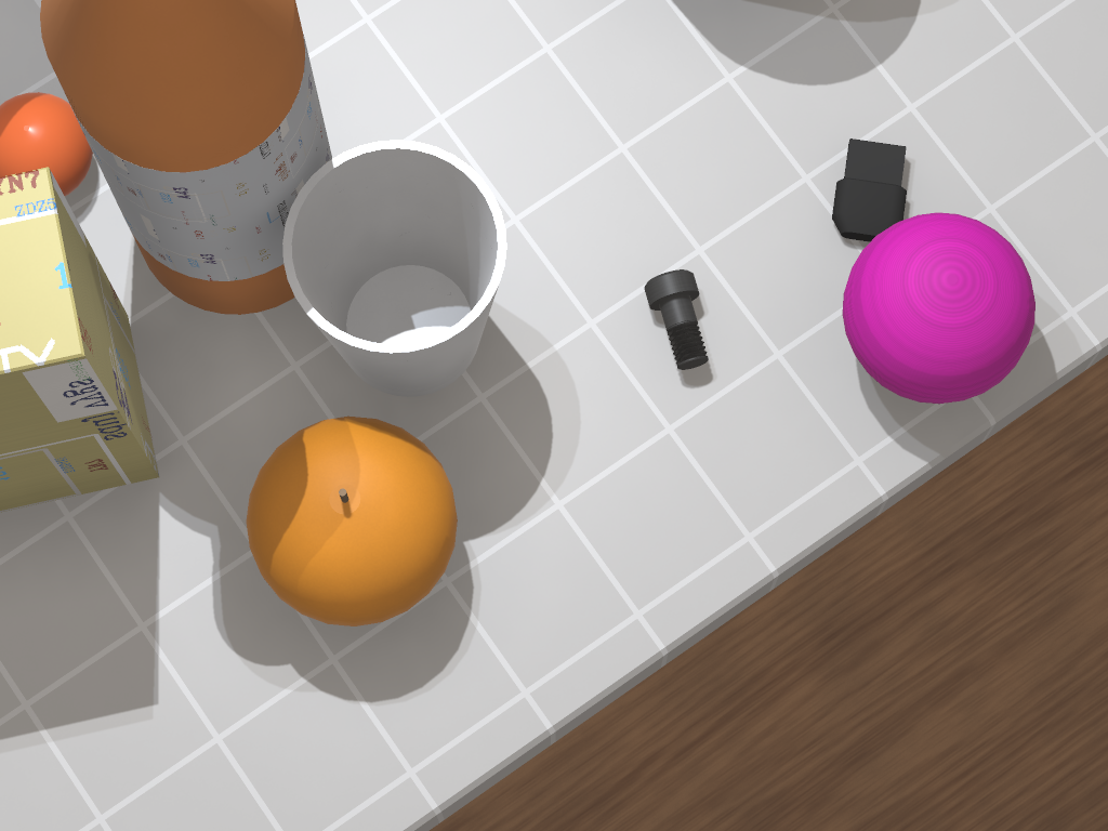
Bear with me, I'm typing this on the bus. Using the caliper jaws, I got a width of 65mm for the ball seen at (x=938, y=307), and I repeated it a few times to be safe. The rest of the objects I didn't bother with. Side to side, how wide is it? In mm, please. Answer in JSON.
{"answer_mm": 65}
